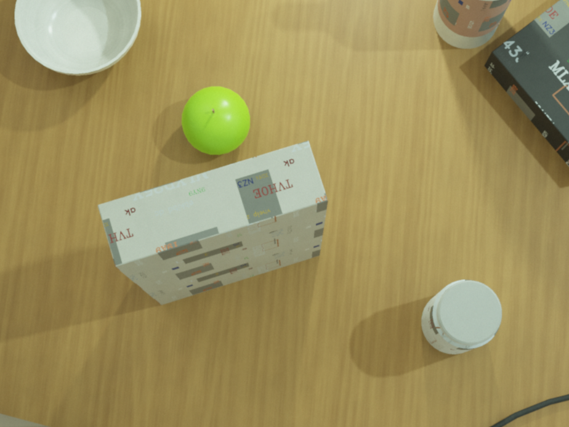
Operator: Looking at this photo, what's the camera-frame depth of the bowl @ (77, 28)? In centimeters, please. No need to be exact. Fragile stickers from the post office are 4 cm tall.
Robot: 128 cm, roughly.
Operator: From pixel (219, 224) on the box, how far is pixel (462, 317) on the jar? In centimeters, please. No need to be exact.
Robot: That's roughly 31 cm.
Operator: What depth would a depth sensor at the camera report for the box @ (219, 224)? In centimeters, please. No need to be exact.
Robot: Its depth is about 91 cm.
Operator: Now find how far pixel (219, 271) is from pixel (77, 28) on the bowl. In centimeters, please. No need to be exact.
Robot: Estimated: 36 cm.
